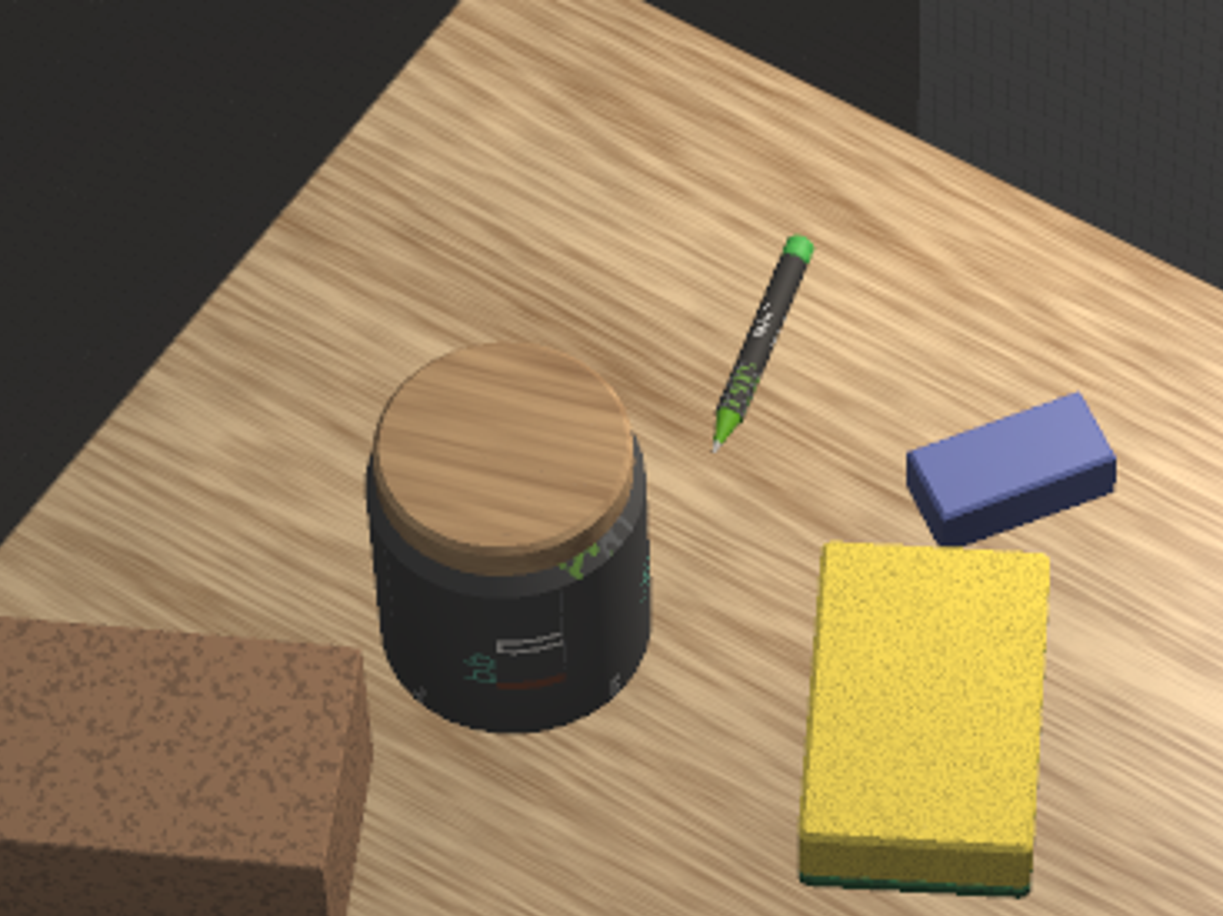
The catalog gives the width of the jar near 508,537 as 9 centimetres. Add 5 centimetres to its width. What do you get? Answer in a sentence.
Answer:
That comes to 14 centimetres.
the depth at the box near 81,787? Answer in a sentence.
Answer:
The box near 81,787 has a depth from the camera of 209 centimetres.
